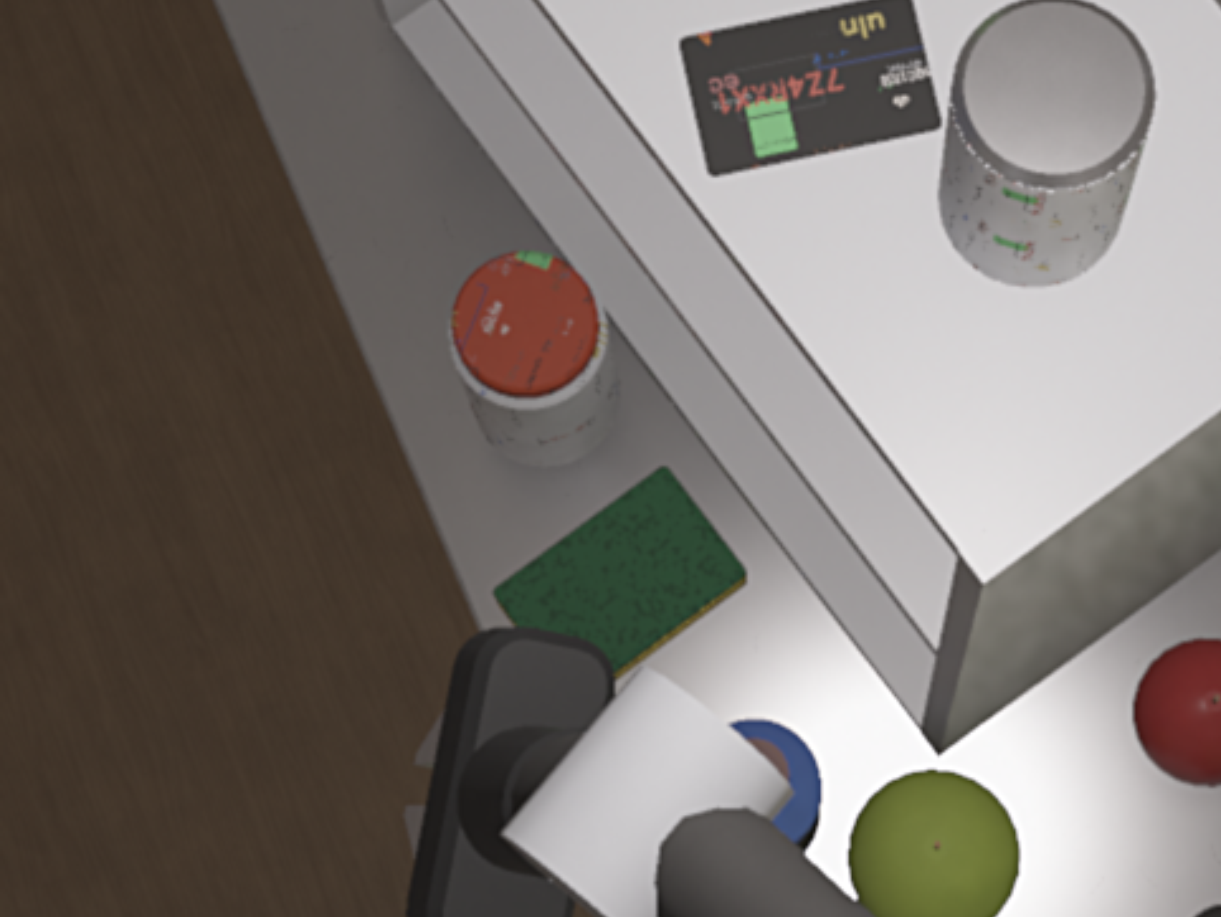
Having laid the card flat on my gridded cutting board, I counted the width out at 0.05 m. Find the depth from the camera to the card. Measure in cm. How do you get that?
Actual size ~ 5.0 cm (as stated)
Opposite edges: (795, 12), (825, 153)
Apparent size = sqrt((825 - 795)**2 + (153 - 12)**2) = 144 px
Focal length ~ 3490 px
Depth = focal length * actual size / apparent size = 3490 * 5.0 / 144 = 121.2 cm
